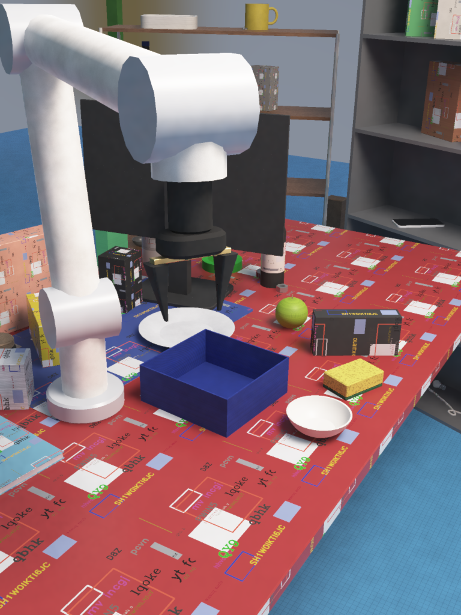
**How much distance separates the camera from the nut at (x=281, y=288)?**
1.78 metres.

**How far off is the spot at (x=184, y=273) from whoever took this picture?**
1.72 metres.

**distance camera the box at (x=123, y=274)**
1.62 metres.

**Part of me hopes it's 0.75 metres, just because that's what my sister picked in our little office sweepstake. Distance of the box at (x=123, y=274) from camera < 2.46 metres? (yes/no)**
Yes.

